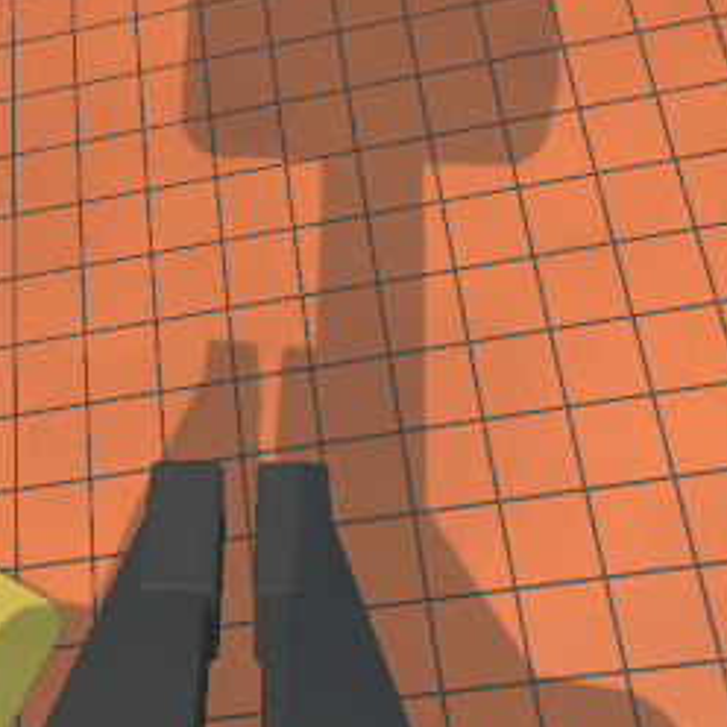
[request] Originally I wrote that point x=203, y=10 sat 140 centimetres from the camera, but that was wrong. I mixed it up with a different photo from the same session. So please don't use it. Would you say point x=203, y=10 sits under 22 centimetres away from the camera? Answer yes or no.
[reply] yes
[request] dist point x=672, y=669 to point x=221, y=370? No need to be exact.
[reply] roughly 7 centimetres
